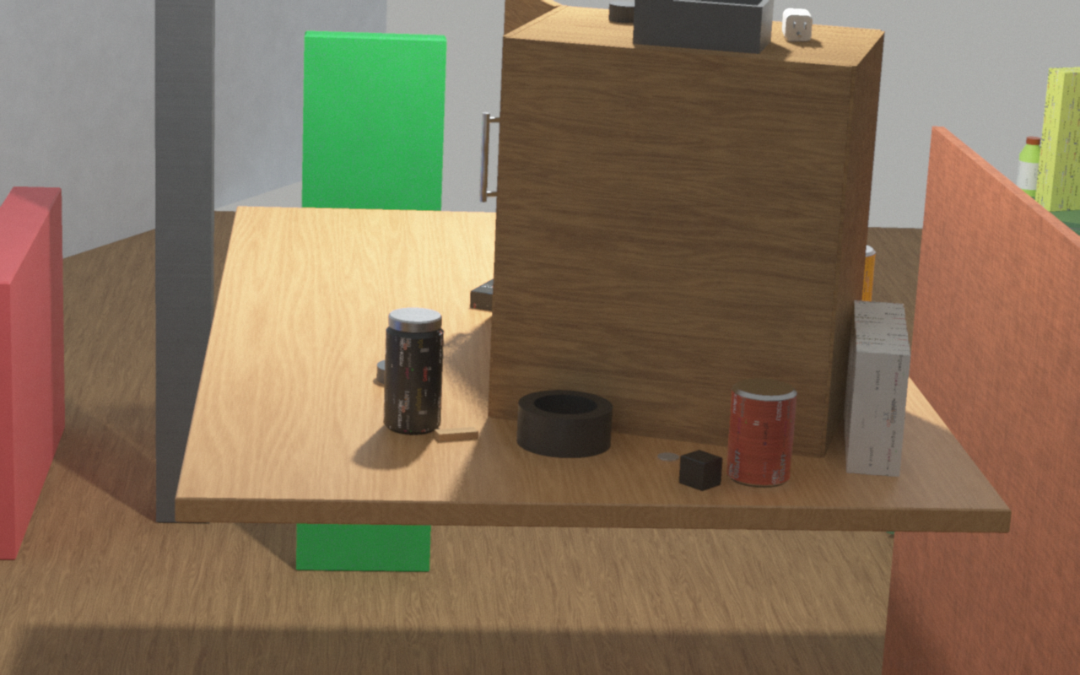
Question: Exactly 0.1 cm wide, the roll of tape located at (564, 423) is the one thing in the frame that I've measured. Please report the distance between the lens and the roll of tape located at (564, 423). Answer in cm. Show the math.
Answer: 0.1 cm can't be right, so I'll go by the picture.
True span ≈ 11.0 cm
Opposite edges: (517, 422), (610, 426)
Span in the image = √((610 − 517)² + (426 − 422)²) = 93 px
Focal length ≈ 2330 px
Depth = focal length × true span ÷ span in the image = 2330 × 11.0 ÷ 93 = 275.6 cm
